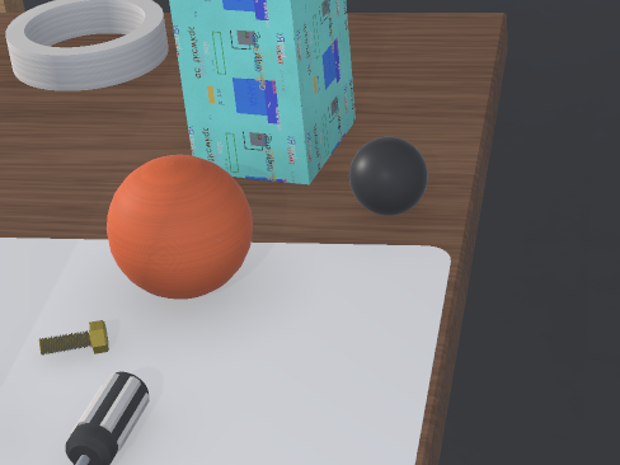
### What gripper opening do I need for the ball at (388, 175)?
about 3.9 centimeters

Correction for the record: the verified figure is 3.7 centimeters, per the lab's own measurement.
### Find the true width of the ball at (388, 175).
3.7 centimeters

